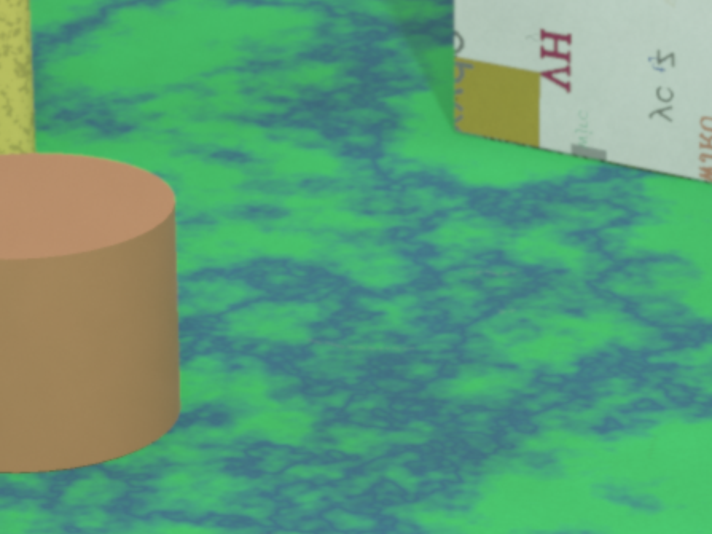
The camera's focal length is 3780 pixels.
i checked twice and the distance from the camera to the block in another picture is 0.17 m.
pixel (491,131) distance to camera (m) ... 0.57
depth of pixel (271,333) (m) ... 0.499
